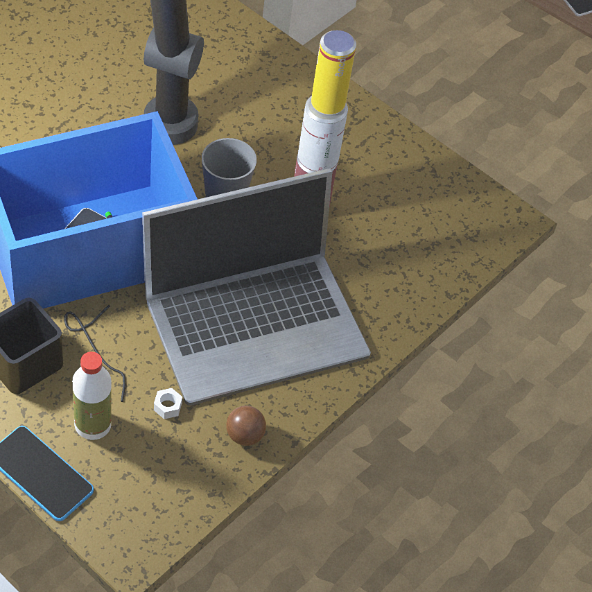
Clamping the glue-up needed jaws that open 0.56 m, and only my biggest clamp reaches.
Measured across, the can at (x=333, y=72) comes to 0.05 m.
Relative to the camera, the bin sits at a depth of 2.29 m.
